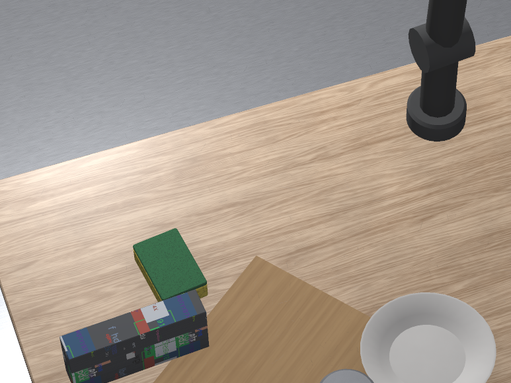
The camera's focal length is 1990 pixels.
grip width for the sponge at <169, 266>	7 cm
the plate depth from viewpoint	253 cm
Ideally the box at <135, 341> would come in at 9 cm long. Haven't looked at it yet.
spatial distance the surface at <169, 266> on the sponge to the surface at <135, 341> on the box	15 cm
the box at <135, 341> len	18 cm
